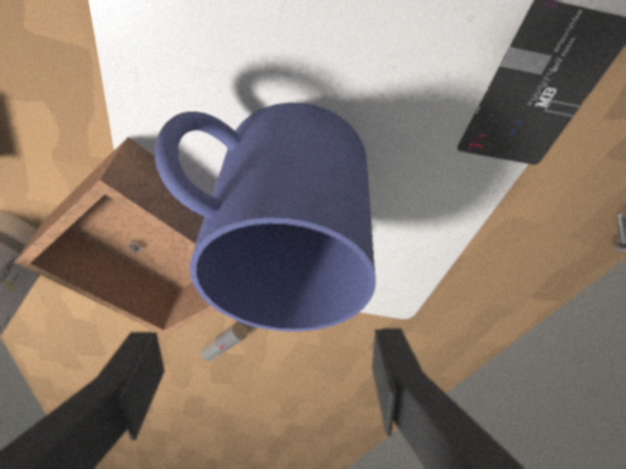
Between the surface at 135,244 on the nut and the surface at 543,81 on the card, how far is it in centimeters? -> About 29.2 cm.
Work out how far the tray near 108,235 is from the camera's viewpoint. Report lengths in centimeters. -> About 31.5 cm.
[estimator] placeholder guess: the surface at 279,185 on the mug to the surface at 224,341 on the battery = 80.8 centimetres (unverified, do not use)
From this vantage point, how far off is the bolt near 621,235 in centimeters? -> About 28.2 cm.
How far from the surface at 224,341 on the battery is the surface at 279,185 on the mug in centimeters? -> About 26.9 cm.
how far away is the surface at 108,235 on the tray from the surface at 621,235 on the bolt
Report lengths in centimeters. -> About 37.5 cm.
